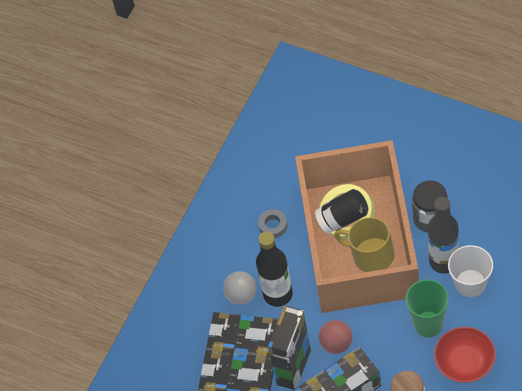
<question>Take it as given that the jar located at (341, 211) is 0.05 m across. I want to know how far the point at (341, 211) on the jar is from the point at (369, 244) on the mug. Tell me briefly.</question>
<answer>I get 0.08 m.</answer>
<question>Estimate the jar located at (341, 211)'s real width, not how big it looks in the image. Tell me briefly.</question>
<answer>0.05 m wide.</answer>
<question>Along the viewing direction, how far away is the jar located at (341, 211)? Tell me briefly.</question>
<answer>The depth is 3.1 m.</answer>
